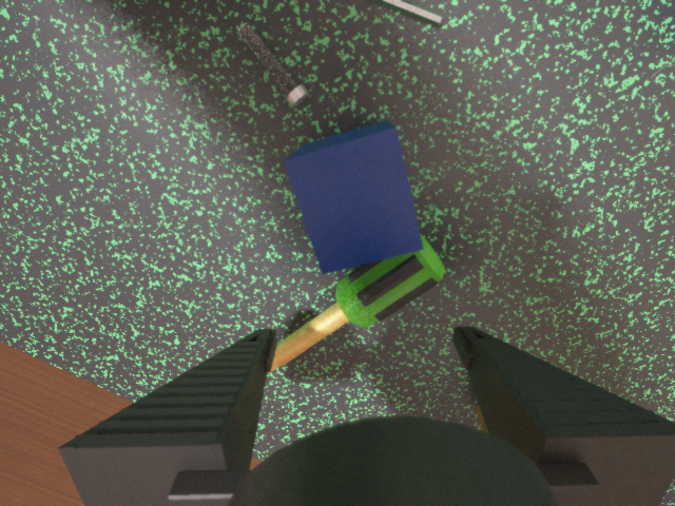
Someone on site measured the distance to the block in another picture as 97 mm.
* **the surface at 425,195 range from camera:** 145 mm.
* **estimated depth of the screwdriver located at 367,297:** 138 mm.
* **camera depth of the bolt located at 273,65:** 125 mm.
